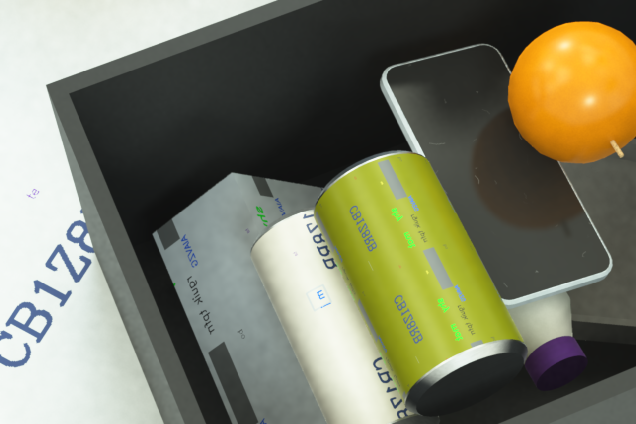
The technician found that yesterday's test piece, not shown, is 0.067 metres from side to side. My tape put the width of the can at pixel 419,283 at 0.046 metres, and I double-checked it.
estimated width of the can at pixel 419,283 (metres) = 0.046
